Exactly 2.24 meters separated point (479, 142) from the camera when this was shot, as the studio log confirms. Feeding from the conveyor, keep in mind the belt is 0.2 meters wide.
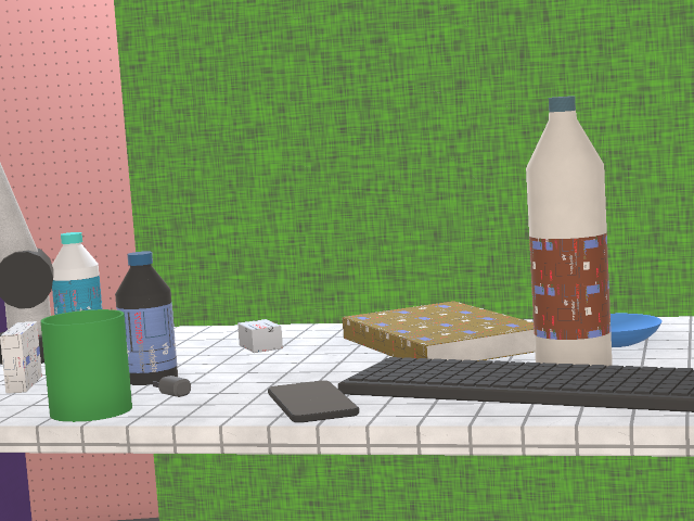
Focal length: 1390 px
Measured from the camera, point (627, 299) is 2.22 meters away.
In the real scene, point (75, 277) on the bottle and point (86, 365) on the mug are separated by 0.47 meters, point to point.
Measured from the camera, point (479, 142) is 2.24 meters away.
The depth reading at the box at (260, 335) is 1.82 meters.
